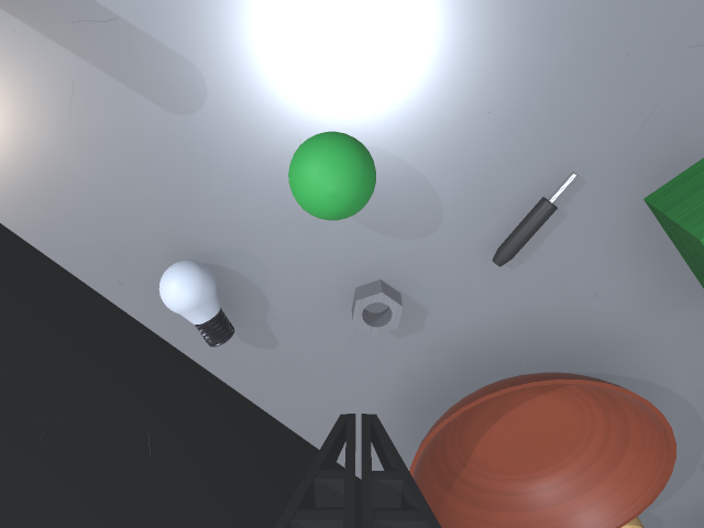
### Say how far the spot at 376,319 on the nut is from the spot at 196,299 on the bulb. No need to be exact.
0.1 m

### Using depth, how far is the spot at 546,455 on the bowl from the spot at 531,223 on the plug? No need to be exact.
0.18 m

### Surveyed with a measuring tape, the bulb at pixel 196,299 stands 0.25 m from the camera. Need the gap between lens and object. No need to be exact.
0.25 m

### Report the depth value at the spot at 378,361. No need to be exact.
0.3 m

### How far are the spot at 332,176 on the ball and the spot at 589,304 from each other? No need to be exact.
0.17 m

